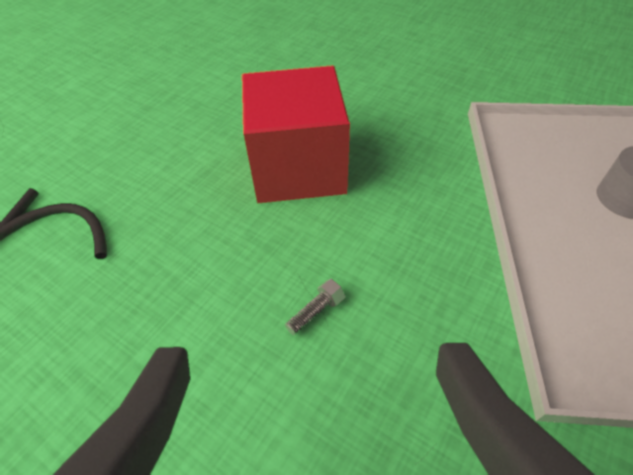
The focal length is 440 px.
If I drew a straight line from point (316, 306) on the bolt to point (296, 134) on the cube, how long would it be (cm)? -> 9.3
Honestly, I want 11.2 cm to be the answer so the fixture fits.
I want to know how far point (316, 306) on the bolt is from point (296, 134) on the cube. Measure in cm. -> 9.3
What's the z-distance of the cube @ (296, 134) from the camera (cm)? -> 23.7
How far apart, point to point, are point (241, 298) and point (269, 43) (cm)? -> 26.9
